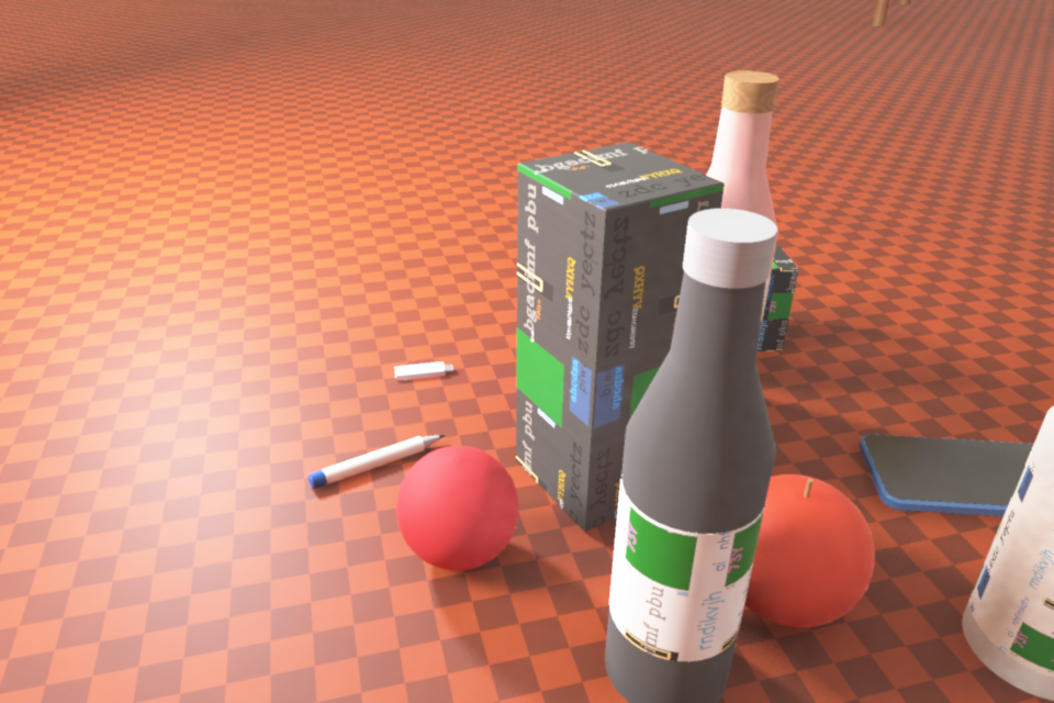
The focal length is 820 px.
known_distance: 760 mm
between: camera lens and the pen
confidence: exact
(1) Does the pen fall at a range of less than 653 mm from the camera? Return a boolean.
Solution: False
